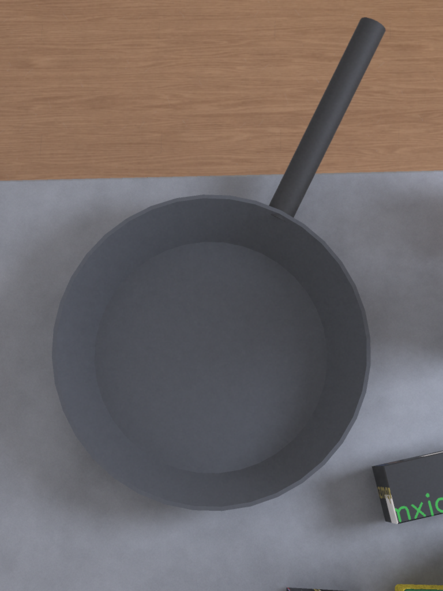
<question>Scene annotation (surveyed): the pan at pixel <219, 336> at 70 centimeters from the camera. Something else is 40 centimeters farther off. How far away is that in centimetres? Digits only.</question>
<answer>110</answer>
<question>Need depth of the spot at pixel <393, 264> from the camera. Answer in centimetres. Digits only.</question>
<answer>72.1</answer>
